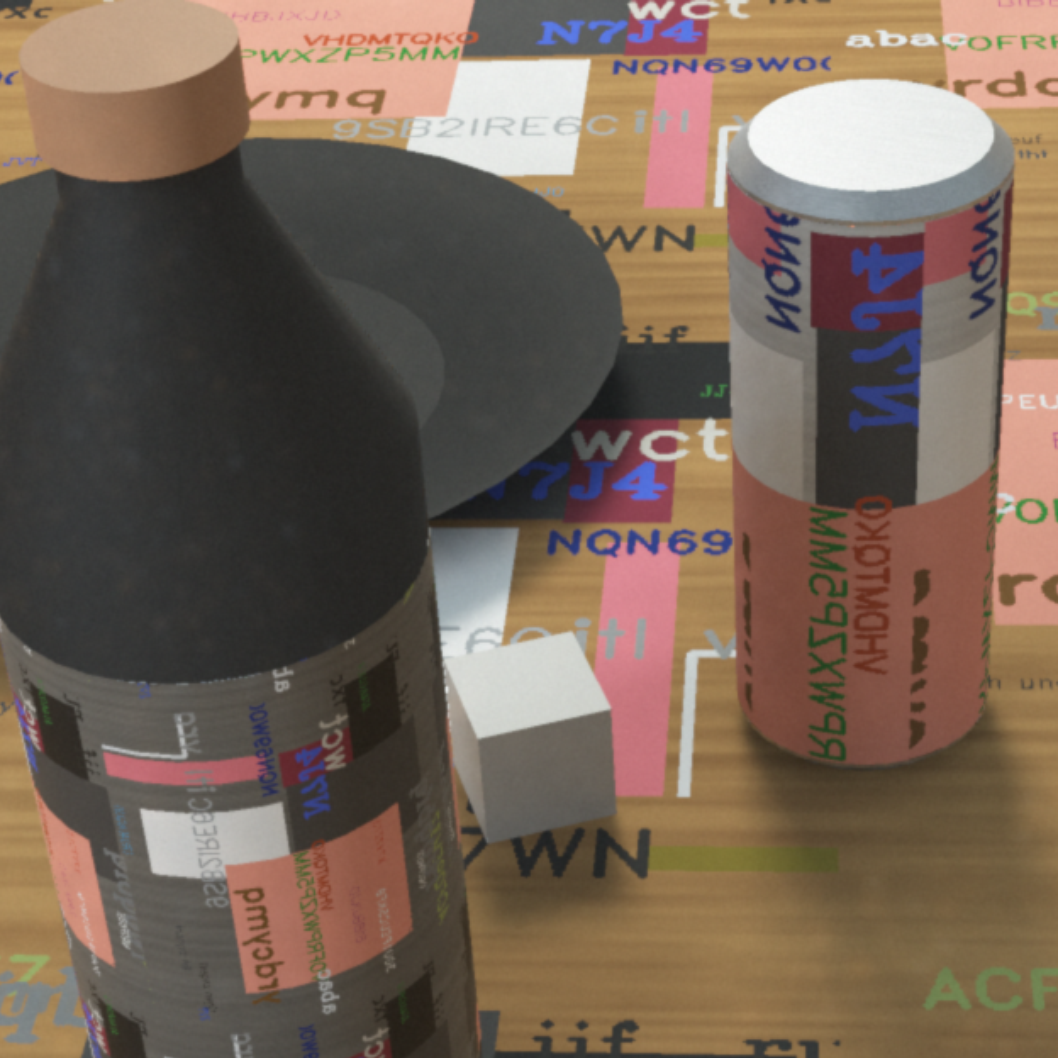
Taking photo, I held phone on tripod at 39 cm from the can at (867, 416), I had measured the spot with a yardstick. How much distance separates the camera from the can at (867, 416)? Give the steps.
Distance from the camera ≈ 39.0 cm, as given
Answer: 39.0 cm
